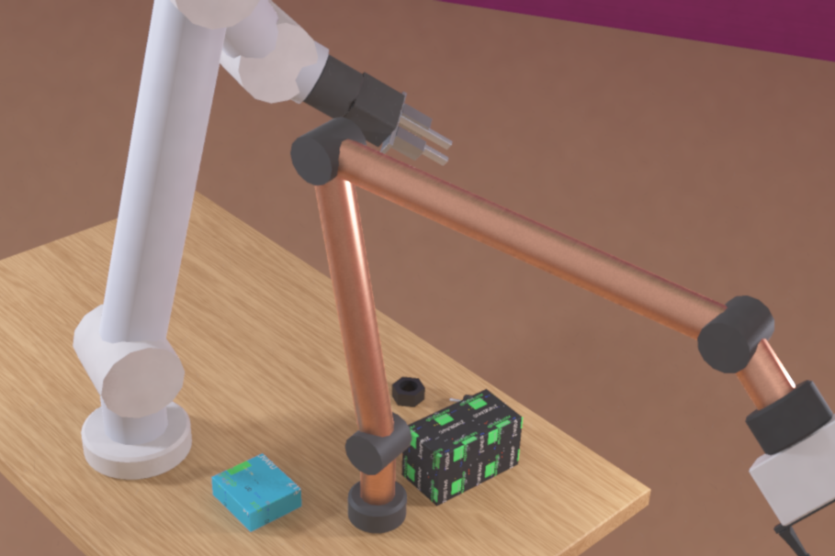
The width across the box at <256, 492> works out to 0.08 m.
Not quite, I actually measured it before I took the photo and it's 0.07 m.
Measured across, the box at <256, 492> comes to 0.07 m.
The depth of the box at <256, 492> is 1.36 m.
